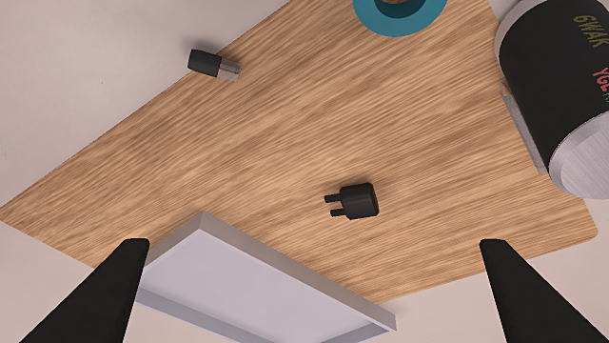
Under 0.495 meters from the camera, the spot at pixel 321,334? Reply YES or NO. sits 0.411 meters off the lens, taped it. YES
